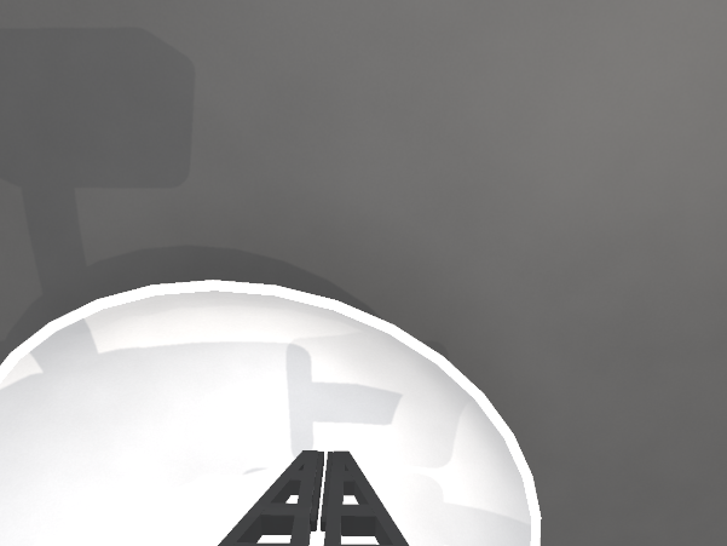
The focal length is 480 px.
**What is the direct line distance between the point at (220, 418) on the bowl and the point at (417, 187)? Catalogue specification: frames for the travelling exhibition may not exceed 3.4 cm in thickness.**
11.8 cm

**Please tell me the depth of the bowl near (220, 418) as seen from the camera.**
18.9 cm

